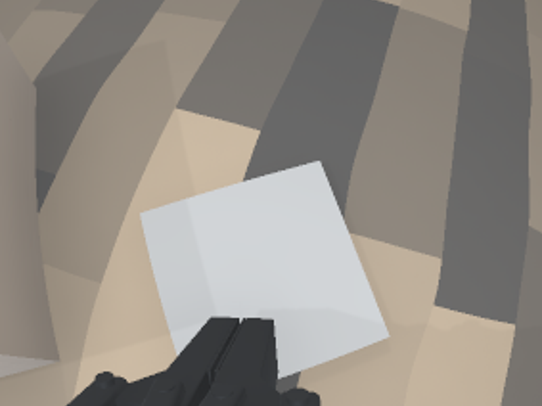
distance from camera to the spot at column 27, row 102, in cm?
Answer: The camera is 15.7 centimetres from the spot at column 27, row 102.
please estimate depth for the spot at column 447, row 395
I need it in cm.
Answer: Roughly 12.4 centimetres.
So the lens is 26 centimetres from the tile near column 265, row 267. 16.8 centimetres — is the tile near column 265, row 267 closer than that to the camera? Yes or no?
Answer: no
